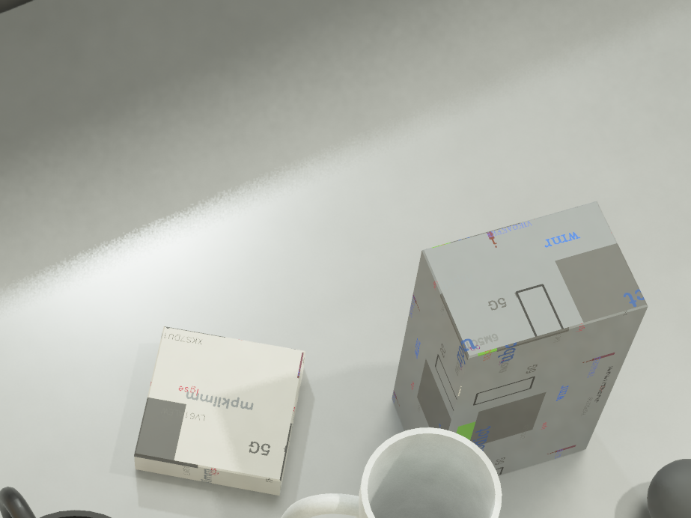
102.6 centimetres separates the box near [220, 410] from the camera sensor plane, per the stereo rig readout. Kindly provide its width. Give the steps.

Depth = 102.6 cm (your figure)
Edge pixels: (147, 396), (293, 423)
Size in the image = √((293 − 147)² + (423 − 396)²) = 148 px
Focal length ≈ 1930 px
True size = depth × size in the image / focal length = 102.6 × 148 / 1930 = 7.9 cm
